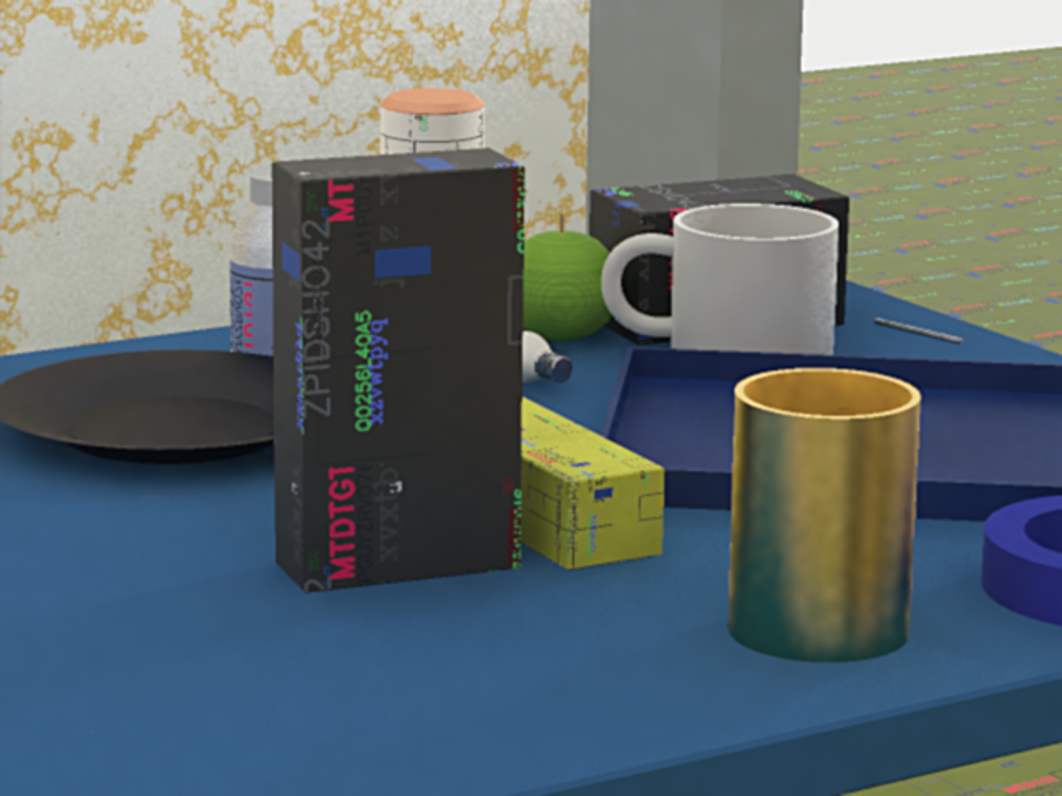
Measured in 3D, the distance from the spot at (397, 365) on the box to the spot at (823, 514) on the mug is 0.19m.
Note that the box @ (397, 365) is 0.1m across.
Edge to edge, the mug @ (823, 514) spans 0.07m.
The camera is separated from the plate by 1.55m.
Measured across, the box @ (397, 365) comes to 0.1m.
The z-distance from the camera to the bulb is 1.59m.
